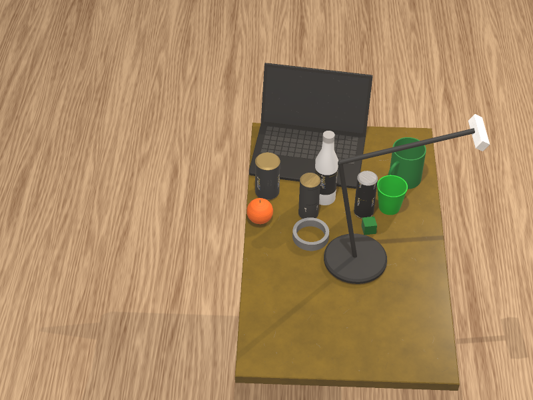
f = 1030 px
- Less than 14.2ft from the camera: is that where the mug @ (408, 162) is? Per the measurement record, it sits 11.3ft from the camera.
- Yes.
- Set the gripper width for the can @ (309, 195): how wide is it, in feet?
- 0.2ft.
